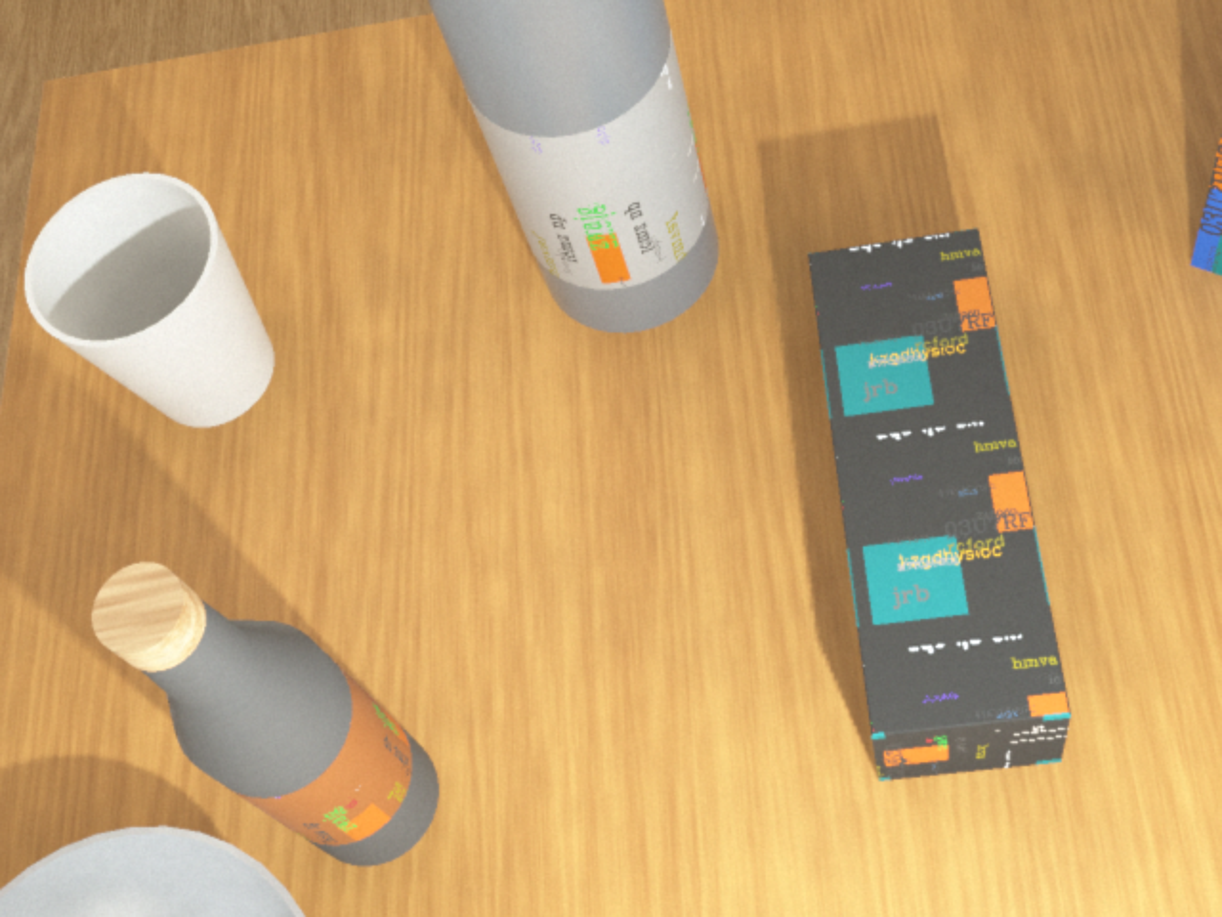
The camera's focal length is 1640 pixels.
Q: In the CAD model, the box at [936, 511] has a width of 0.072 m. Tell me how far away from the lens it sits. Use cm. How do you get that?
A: Physical span = 7.2 cm (your figure)
Endpoints: (844, 521), (1028, 493)
Apparent span = √((1028 − 844)² + (521 − 493)²) = 186 px
Distance from the camera = focal length × physical span / apparent span = 1640 × 7.2 / 186 = 63.5 cm
